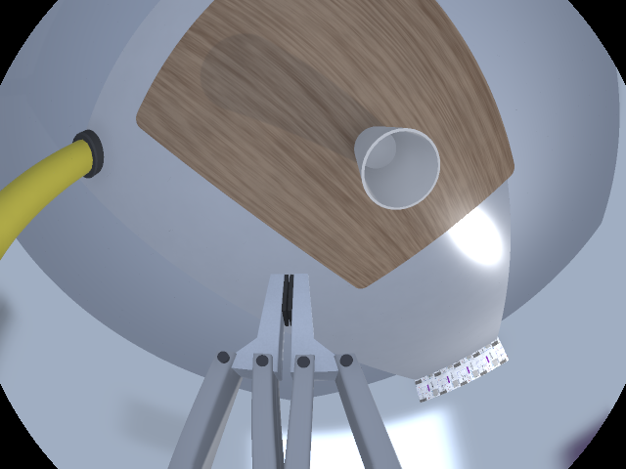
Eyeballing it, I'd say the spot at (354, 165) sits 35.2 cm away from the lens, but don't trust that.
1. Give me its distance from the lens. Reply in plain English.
The range from the camera to the spot at (354, 165) is 28.8 cm.
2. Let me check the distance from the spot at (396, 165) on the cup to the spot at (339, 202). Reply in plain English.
Measured in 3D, the distance from the spot at (396, 165) on the cup to the spot at (339, 202) is 10.2 cm.
